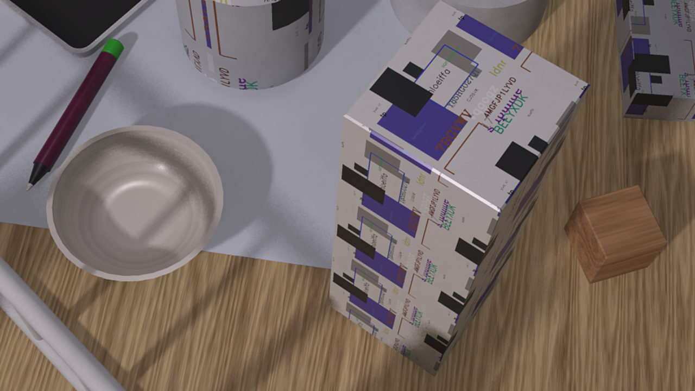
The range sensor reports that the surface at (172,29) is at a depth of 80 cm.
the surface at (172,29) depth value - 80 cm
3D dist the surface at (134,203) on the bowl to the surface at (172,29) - 15.8 cm
